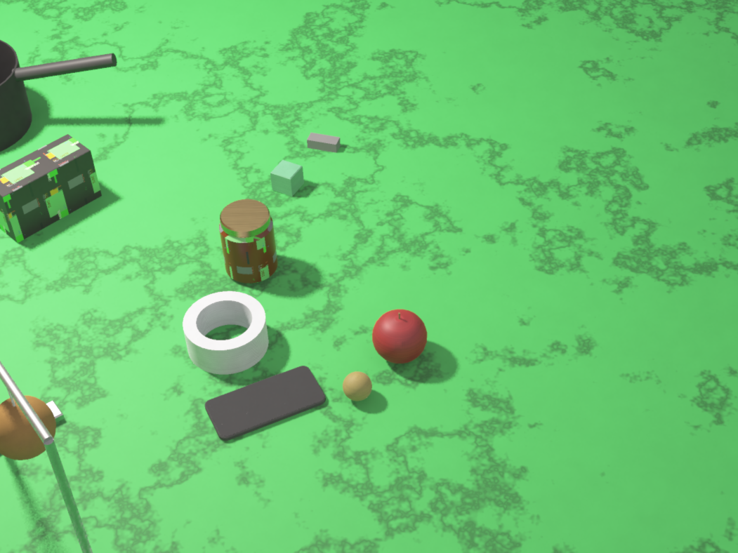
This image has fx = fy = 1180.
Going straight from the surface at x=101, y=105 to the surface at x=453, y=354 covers 0.83 m.
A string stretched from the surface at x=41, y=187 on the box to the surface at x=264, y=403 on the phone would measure 0.52 m.
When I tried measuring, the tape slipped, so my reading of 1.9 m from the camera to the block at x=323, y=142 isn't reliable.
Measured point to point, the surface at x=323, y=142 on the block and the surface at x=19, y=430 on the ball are 0.84 m apart.
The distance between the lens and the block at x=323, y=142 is 1.93 m.
